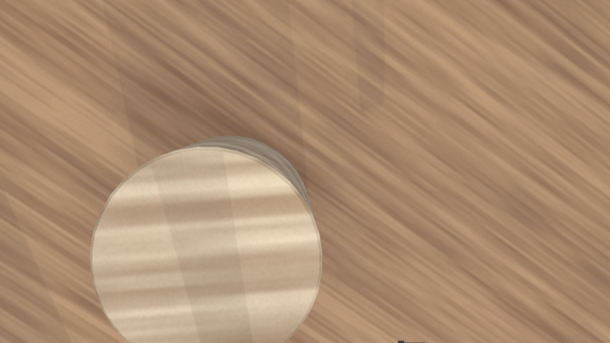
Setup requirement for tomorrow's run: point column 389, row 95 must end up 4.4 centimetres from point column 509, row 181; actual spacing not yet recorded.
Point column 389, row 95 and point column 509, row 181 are 5.2 centimetres apart.
